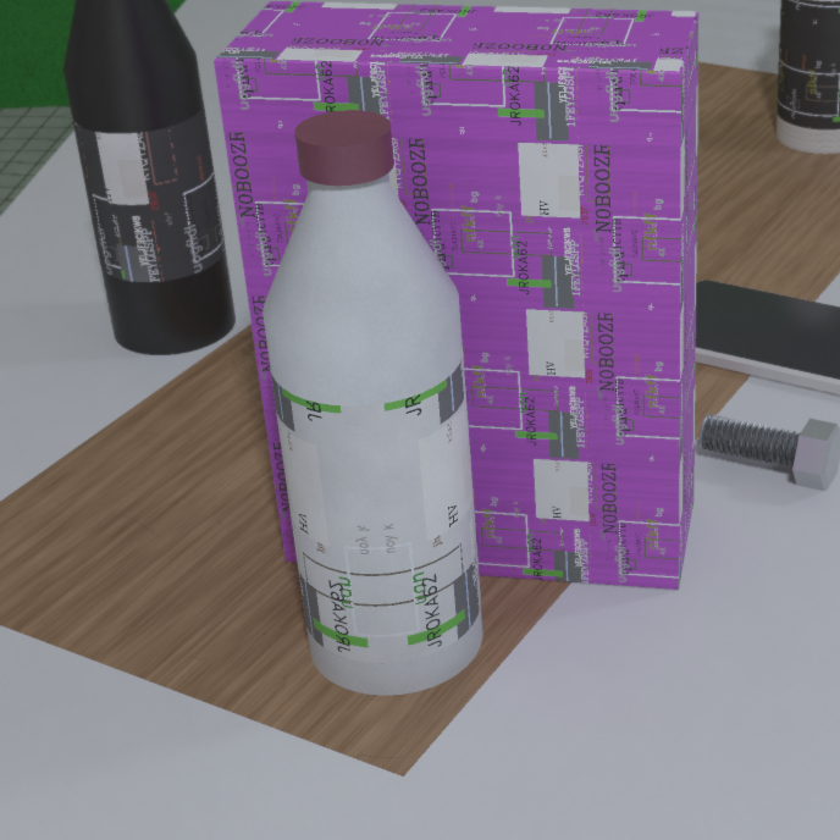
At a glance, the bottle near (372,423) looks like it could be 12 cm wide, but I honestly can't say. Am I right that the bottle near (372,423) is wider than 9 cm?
No
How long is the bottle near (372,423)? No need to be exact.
Roughly 21 cm
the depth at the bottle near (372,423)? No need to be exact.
Roughly 55 cm
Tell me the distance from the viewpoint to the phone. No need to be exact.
Roughly 80 cm
